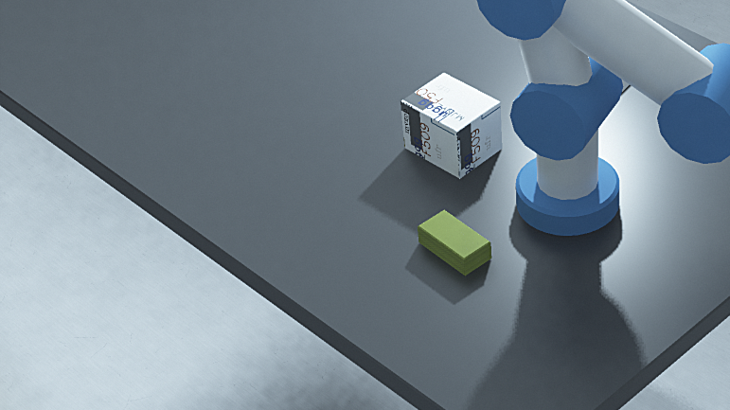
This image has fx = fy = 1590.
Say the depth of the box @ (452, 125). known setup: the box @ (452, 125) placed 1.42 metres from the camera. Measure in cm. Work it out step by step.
Distance from the camera = 142.0 cm, as given
So the depth is 142.0 cm.
